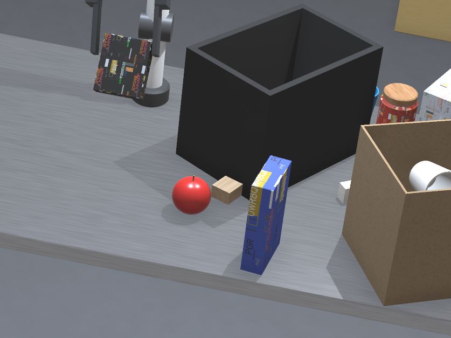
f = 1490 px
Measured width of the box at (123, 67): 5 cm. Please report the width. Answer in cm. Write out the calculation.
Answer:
Physical size = 5.0 cm (from the question)
There's nothing to calculate: the width is 5.0 cm.
